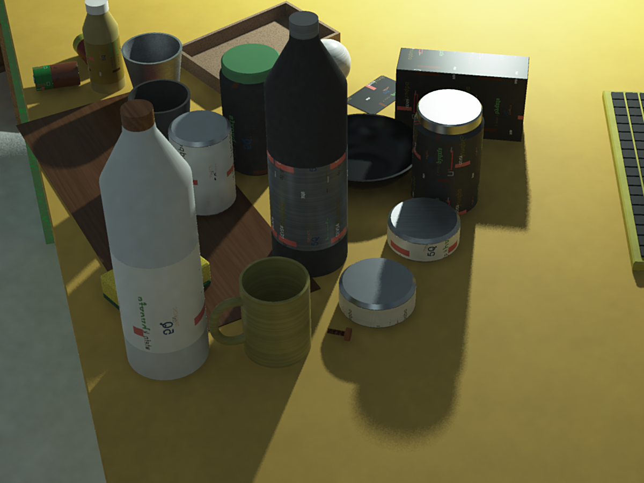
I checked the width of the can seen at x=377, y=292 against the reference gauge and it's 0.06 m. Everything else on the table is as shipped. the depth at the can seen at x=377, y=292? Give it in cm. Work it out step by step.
Physical size = 6.0 cm (given)
Edges: (338, 292), (415, 292)
Apparent size = 415 - 338 = 77 px
Focal length ≈ 1250 px
Distance from the camera = focal length · physical size / apparent size = 1250 · 6.0 / 77 = 97.4 cm
